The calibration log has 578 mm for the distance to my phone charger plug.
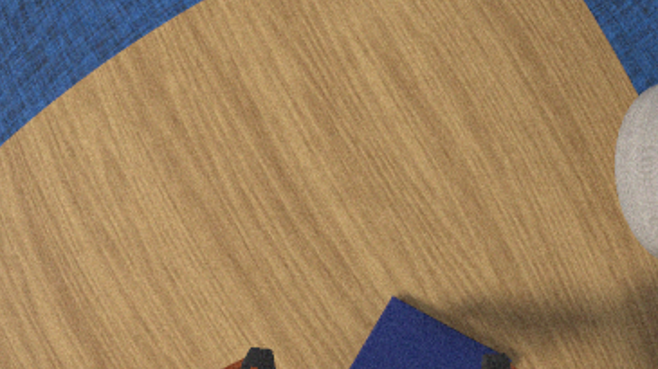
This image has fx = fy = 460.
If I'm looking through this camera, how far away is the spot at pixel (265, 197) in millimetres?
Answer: approx. 199 mm
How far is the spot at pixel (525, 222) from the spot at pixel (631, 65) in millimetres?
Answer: approx. 109 mm
